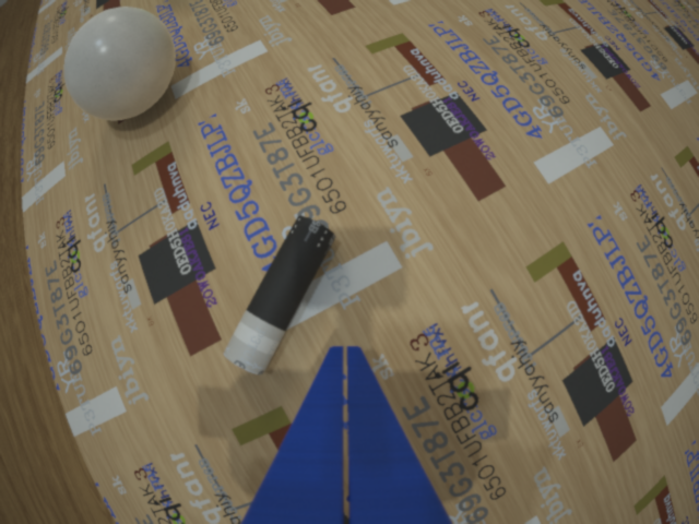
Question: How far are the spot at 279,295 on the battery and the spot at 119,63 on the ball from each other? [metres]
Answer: 0.136 metres

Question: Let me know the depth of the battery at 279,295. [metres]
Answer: 0.137 metres

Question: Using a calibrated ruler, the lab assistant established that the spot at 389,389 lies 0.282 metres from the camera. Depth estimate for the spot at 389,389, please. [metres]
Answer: 0.282 metres

